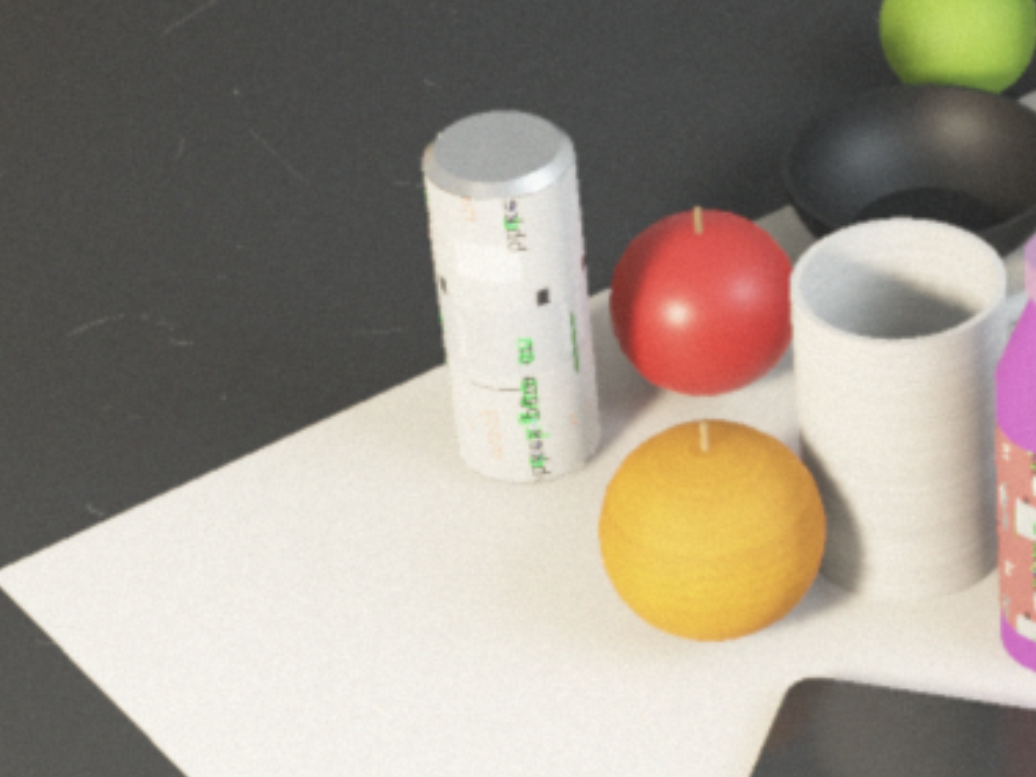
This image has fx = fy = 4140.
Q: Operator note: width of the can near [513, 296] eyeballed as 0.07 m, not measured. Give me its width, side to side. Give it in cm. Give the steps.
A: Depth ~ 147.2 cm
Edge pixels: (443, 307), (585, 289)
Apparent size = sqrt((585 - 443)**2 + (307 - 289)**2) = 143 px
Physical size = depth * apparent size / focal length = 147.2 * 143 / 4140 = 5.1 cm
